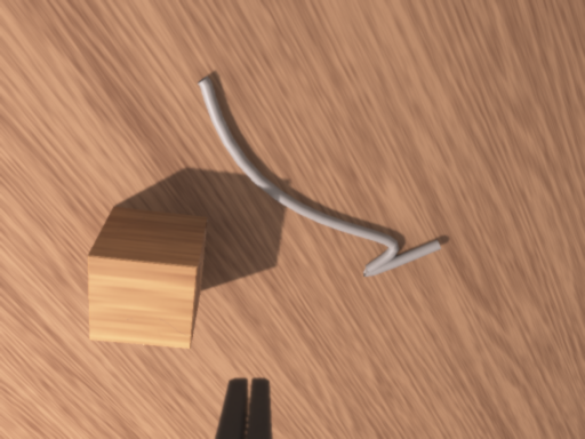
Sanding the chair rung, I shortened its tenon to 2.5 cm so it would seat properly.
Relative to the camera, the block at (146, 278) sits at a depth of 25 cm.
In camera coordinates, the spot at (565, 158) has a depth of 28 cm.
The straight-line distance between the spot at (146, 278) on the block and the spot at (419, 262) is 15 cm.
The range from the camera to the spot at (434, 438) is 37 cm.
